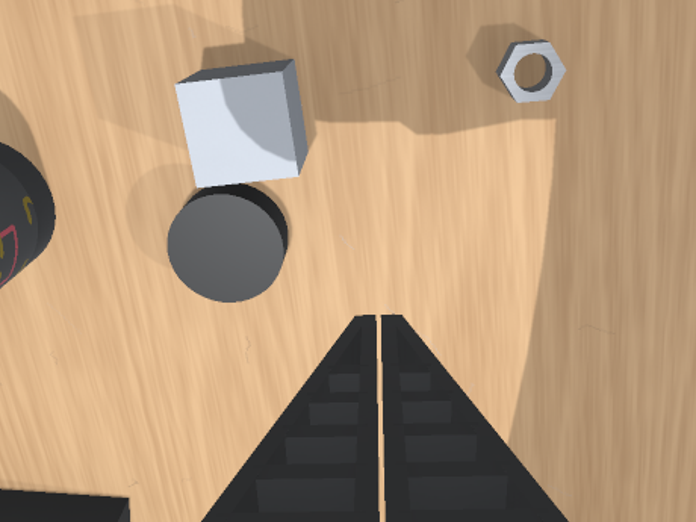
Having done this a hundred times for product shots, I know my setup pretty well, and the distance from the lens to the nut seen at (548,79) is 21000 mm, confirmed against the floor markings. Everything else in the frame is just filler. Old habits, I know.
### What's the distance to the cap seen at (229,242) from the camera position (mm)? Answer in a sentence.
It's about 255 mm away.

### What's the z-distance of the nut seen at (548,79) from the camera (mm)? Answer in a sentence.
I think there's been a mix-up: it looks like 235 mm, not 21000 mm.

